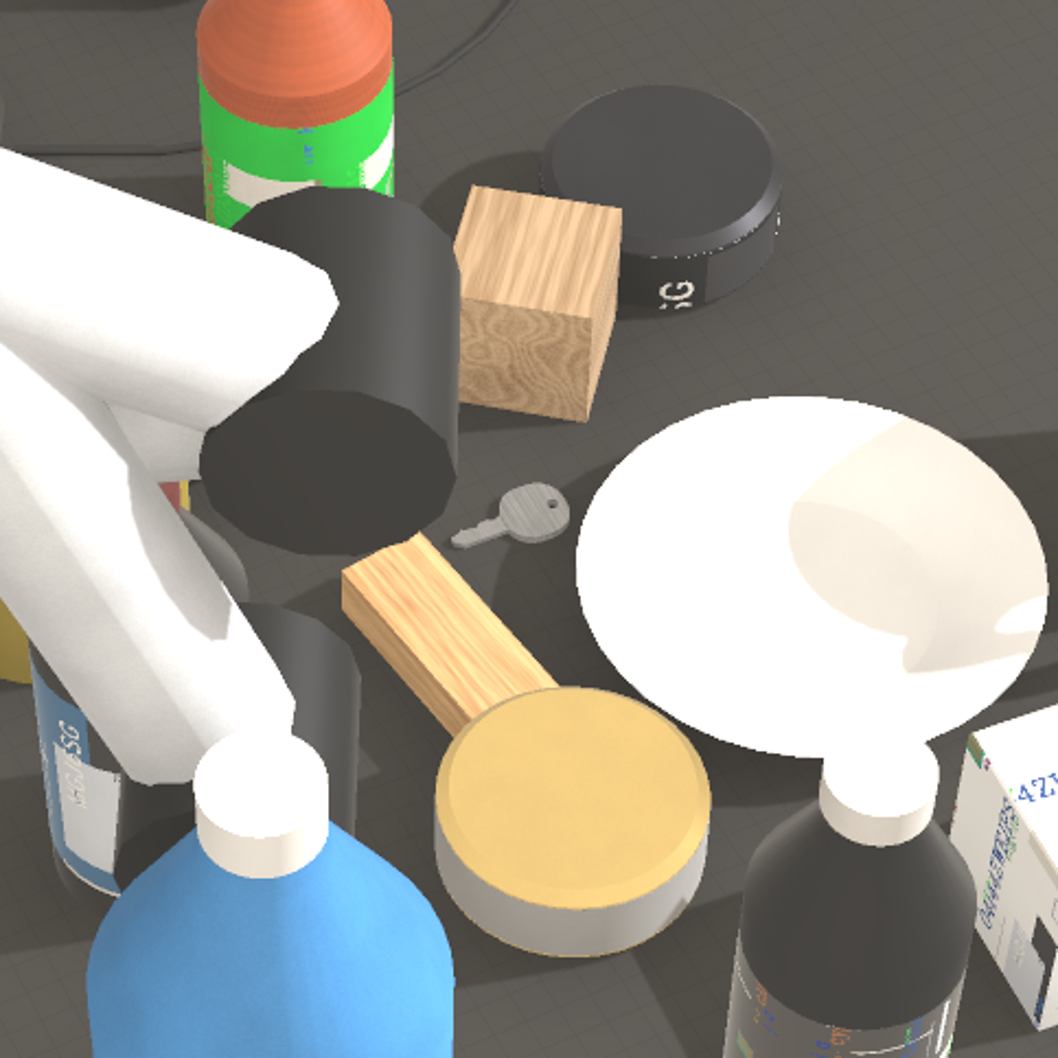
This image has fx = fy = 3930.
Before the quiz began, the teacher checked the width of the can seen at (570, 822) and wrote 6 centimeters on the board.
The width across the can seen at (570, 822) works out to 6 centimeters.
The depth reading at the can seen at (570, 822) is 86 centimeters.
